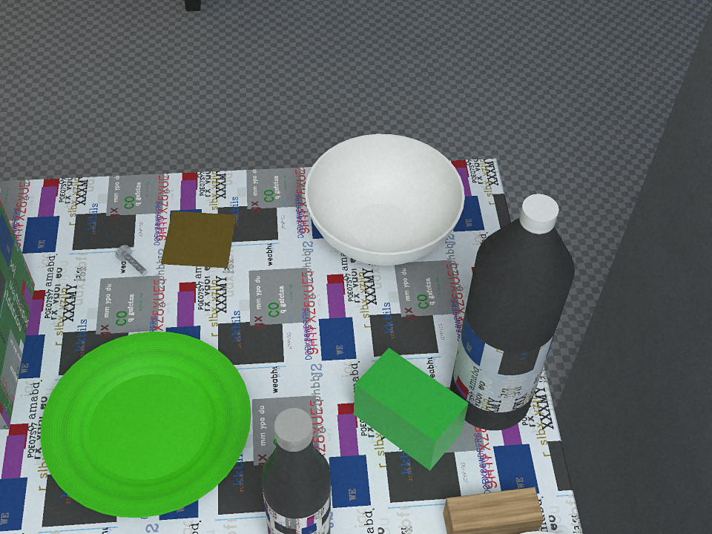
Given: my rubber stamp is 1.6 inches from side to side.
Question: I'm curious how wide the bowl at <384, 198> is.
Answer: I'd say 7 inches.

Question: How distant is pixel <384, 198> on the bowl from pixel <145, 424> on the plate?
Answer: About 16 inches.

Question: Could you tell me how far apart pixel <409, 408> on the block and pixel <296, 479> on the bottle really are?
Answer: ~8 inches

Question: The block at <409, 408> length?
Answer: Looks like 5 inches.

